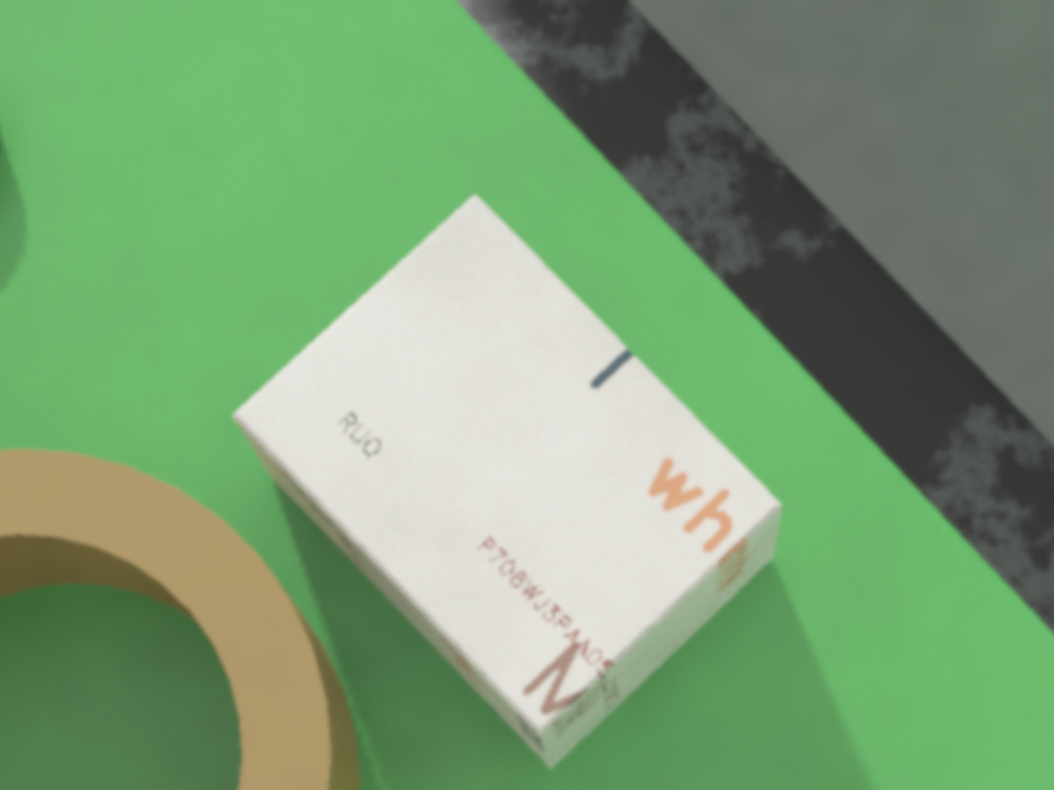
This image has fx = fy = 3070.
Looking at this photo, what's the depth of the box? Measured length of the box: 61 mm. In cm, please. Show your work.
Real size ≈ 6.1 cm (your figure)
Opposite edges: (351, 308), (676, 648)
Apparent size = √((676 - 351)² + (648 - 308)²) = 470 px
Distance = focal length × real size / apparent size = 3070 × 6.1 / 470 = 39.8 cm
